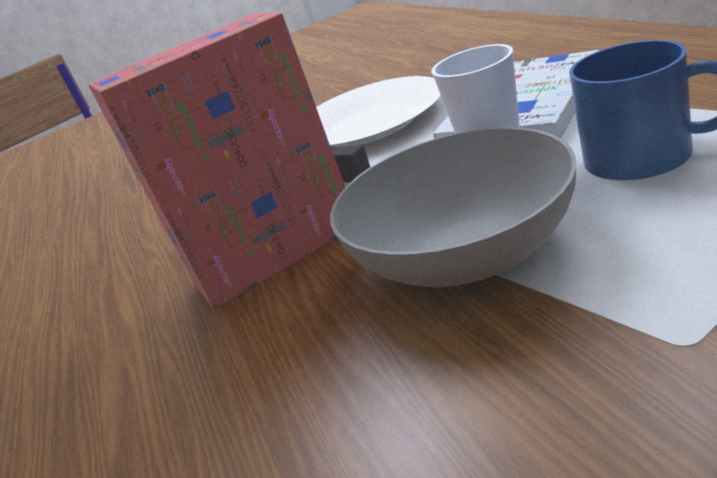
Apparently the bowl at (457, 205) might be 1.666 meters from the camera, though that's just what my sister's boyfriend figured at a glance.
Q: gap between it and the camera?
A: It's about 0.566 meters away.
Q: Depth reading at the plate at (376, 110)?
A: About 0.877 meters from the camera.
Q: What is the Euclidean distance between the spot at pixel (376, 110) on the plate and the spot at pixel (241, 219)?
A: Looks like 0.379 meters.
